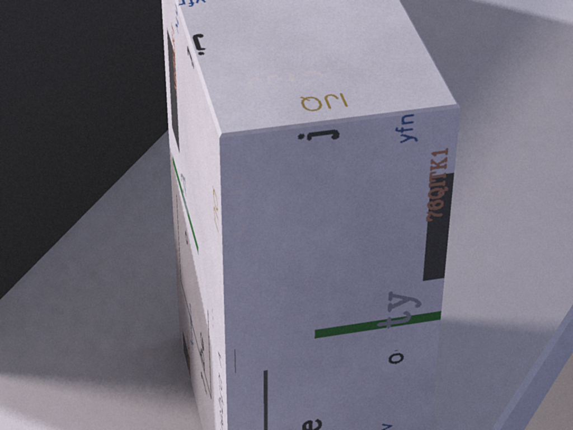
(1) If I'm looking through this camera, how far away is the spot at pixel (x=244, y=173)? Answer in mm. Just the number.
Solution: 385
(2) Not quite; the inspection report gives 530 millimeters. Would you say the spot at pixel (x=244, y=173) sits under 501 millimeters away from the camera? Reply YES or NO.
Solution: NO.
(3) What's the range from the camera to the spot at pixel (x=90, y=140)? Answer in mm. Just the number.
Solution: 813
